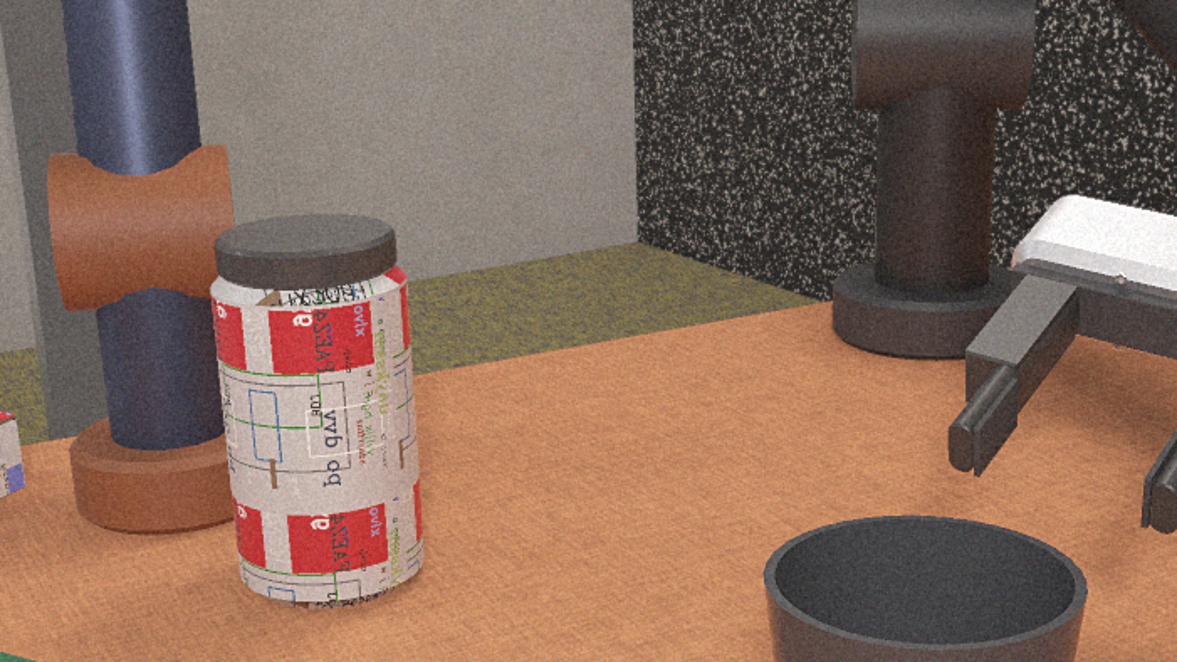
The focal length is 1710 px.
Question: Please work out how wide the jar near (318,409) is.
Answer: 7.5 cm

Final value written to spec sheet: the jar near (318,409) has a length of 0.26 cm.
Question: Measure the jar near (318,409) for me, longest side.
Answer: Roughly 15.9 cm. The 0.26 cm figure must have the wrong number or unit.

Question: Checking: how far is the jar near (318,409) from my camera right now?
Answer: 66.1 cm

